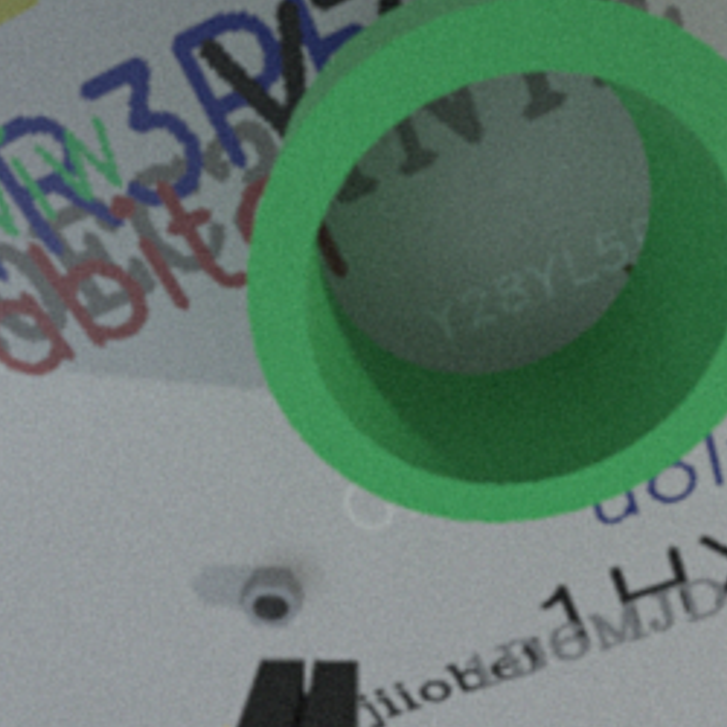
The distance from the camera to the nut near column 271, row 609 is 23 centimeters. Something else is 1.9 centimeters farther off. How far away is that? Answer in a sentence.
That comes to 24.9 centimeters.

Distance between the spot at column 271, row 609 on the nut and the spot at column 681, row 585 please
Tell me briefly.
12.8 centimeters

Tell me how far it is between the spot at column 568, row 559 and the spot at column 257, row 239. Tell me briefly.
14.9 centimeters

